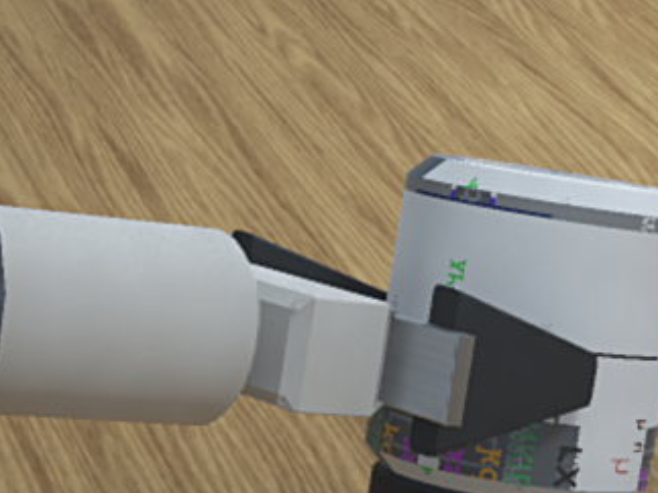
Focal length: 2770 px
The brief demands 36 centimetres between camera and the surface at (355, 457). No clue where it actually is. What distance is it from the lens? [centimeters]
126.3 centimetres

